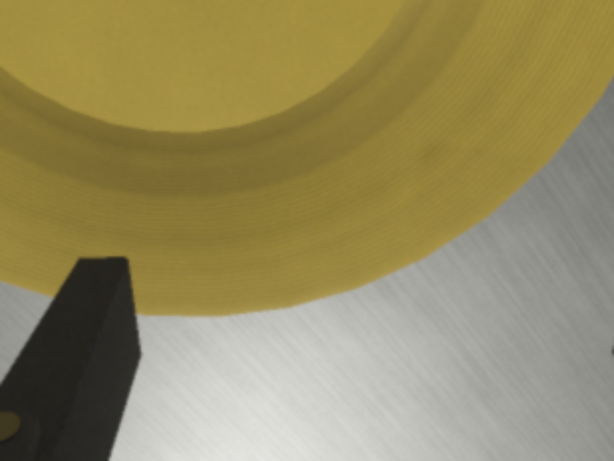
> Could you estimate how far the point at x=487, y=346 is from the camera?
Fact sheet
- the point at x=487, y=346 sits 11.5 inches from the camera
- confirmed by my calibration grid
11.5 inches
